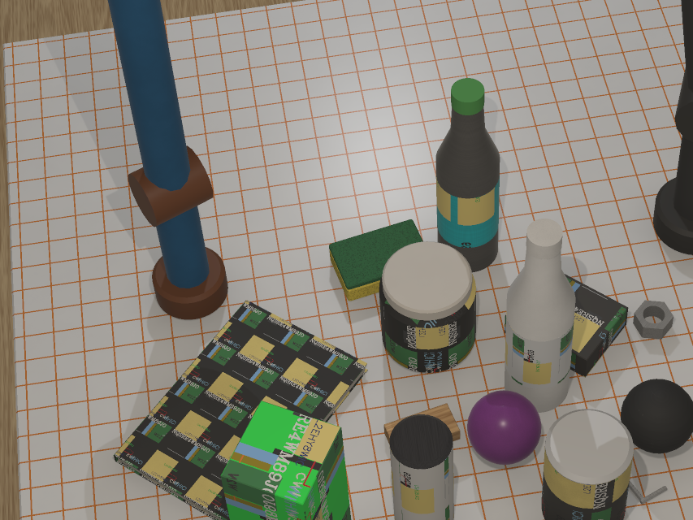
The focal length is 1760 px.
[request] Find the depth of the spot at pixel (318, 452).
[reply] 1.41 m
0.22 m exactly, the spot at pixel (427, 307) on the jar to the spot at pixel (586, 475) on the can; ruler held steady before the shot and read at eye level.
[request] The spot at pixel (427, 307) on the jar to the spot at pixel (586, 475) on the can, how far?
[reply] 0.22 m
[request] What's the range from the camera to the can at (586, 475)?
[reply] 1.44 m
